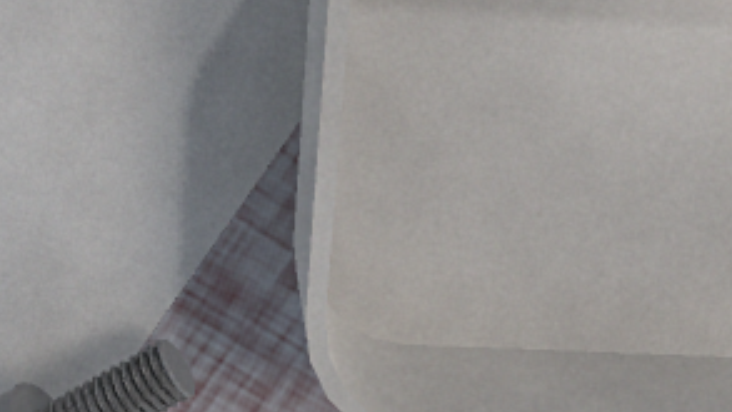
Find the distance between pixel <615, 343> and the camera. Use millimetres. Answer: 321 mm
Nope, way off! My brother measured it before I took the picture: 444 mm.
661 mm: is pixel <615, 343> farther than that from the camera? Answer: No
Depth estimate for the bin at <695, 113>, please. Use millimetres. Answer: 418 mm
